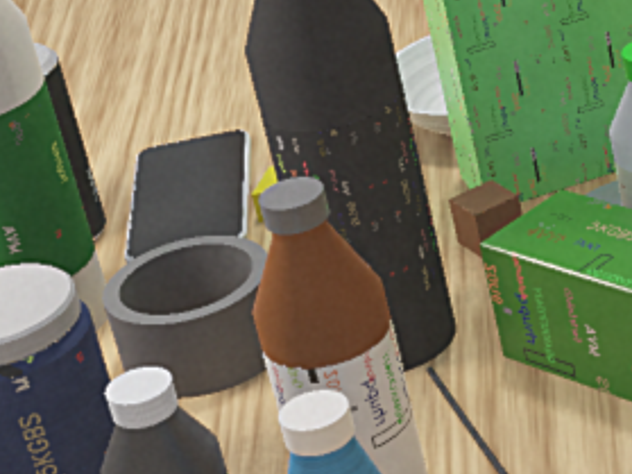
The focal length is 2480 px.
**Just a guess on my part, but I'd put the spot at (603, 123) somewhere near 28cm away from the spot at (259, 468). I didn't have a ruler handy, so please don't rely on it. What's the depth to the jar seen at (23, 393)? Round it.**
123cm

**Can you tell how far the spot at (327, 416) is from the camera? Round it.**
104cm

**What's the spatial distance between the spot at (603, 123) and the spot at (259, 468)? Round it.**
33cm

